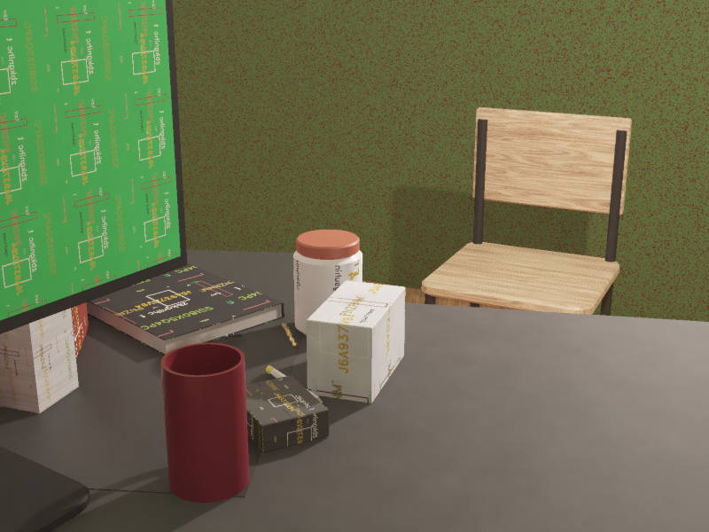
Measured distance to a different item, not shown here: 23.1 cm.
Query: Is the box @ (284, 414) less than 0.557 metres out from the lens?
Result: Nope
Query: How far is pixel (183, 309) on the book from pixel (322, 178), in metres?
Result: Roughly 2.699 metres
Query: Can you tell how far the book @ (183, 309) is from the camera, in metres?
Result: Roughly 1.149 metres
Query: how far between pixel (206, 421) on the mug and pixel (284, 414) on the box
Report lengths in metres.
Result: Roughly 0.122 metres
